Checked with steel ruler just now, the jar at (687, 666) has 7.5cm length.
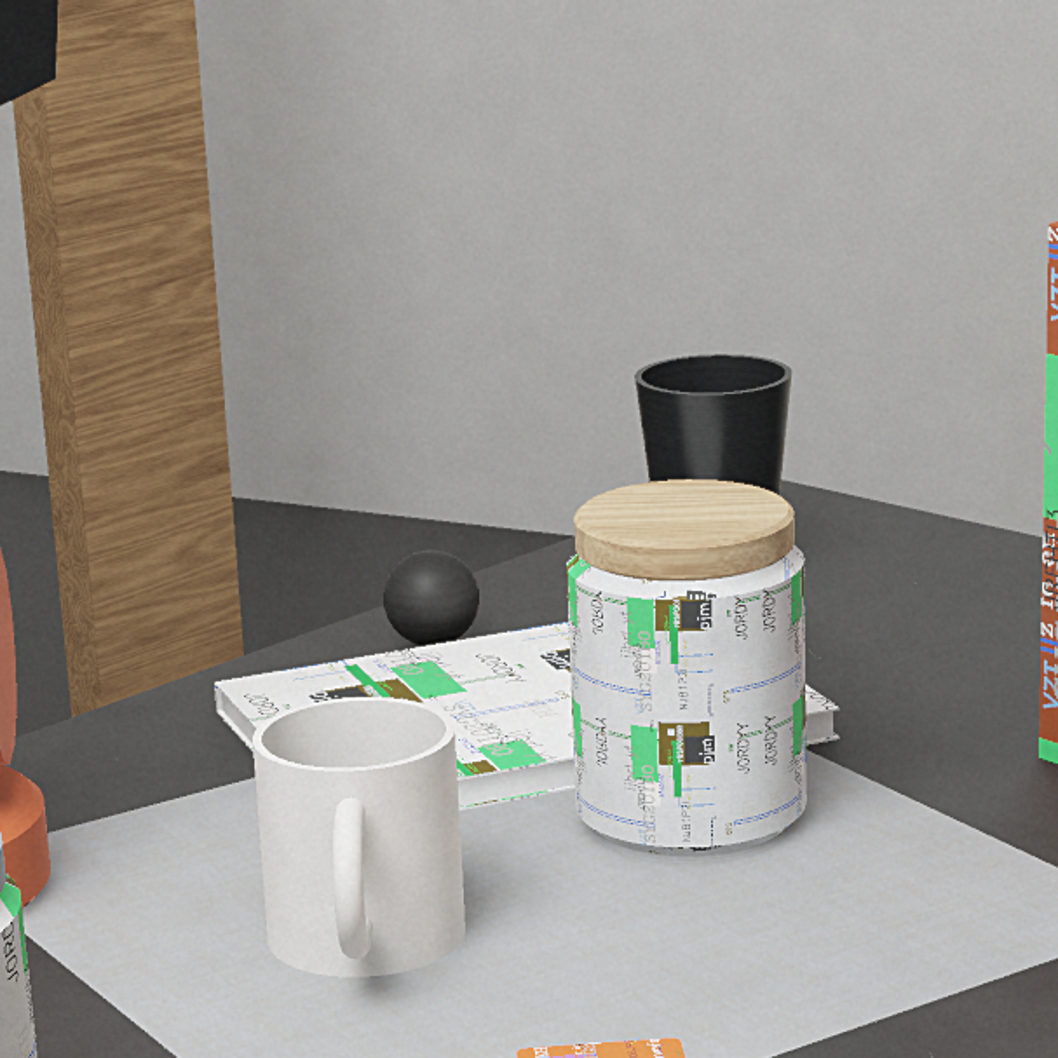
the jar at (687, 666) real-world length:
7.5cm
